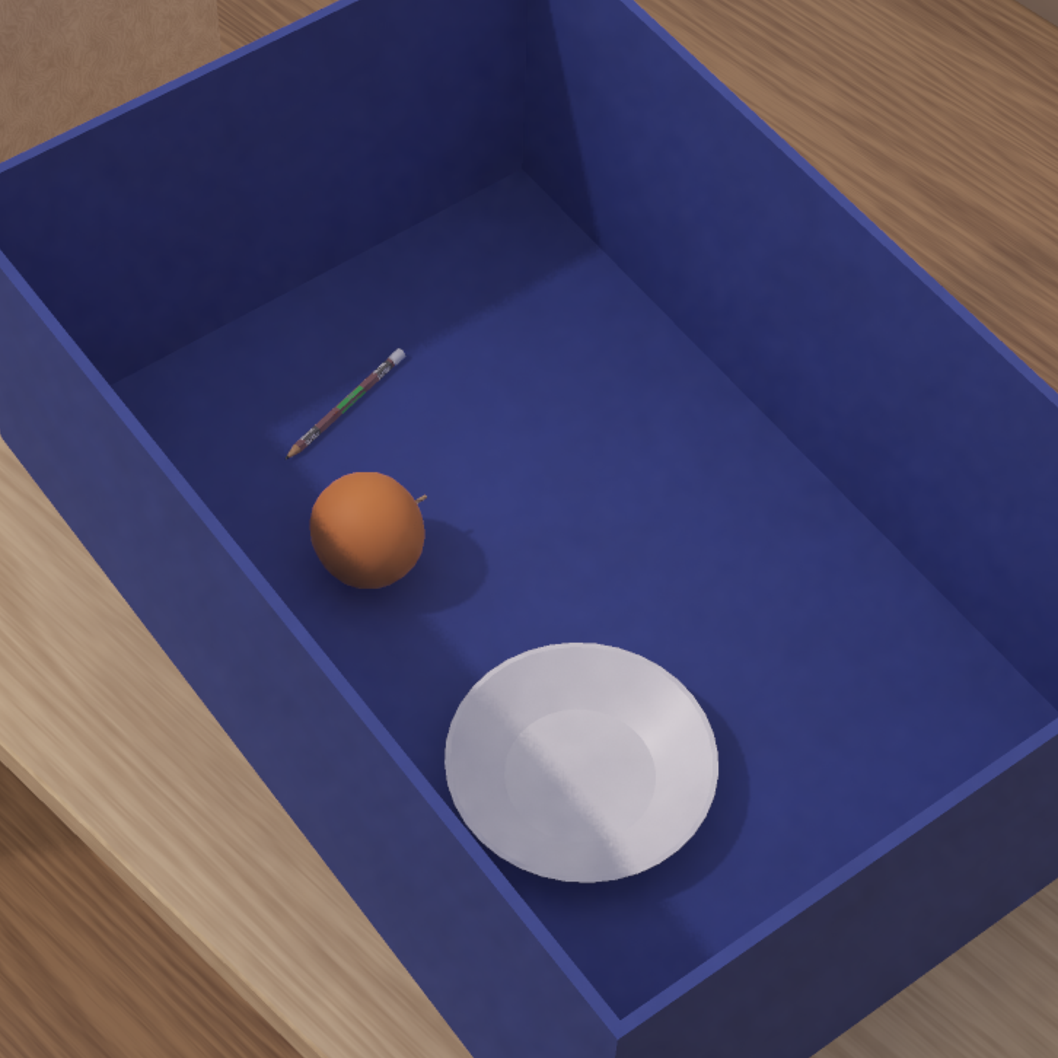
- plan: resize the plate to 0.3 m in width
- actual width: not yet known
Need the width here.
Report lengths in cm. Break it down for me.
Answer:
Distance ≈ 134.5 cm
Endpoints: (445, 762), (717, 762)
Size in the image = 717 − 445 = 272 px
Focal length ≈ 2430 px
True size = distance × size in the image ÷ focal length = 134.5 × 272 ÷ 2430 = 15.1 cm
